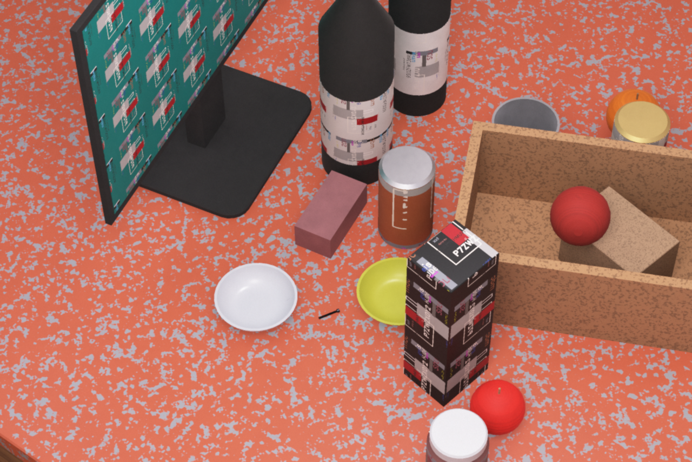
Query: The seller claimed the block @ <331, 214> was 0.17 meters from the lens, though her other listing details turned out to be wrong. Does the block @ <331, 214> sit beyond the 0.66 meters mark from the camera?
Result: Yes.
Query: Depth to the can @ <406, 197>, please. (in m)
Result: Estimated at 2.06 meters.
